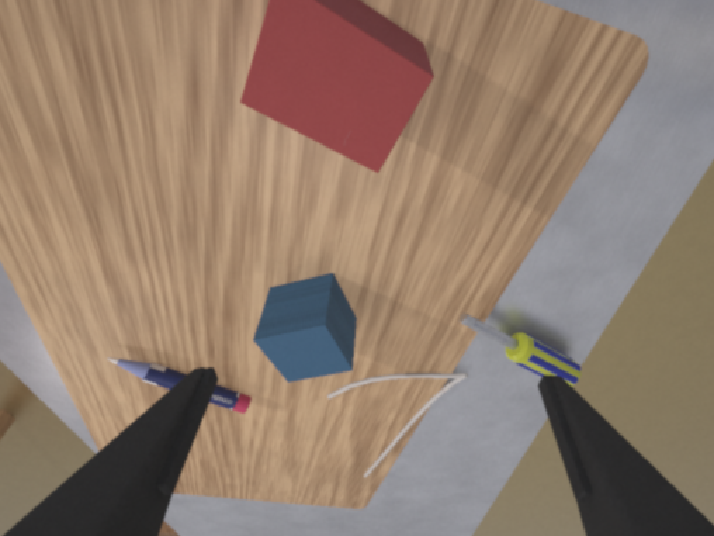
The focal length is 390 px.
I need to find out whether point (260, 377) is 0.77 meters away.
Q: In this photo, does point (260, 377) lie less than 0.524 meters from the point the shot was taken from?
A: Yes
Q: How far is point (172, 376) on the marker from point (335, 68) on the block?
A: Roughly 0.336 meters
